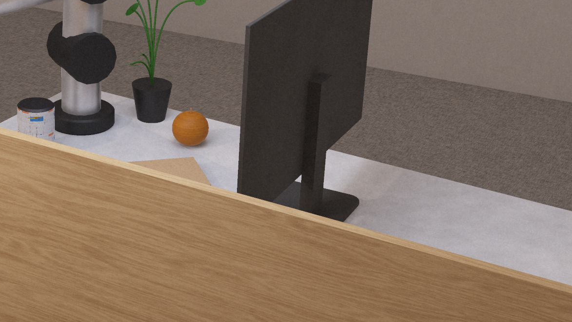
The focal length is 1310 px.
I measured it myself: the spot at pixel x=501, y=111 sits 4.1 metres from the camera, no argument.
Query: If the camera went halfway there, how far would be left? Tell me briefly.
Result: It works out to 2.05 metres.
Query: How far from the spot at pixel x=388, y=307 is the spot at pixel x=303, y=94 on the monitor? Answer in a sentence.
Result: The vector from the spot at pixel x=303, y=94 on the monitor to the spot at pixel x=388, y=307 has a length of 0.51 metres.
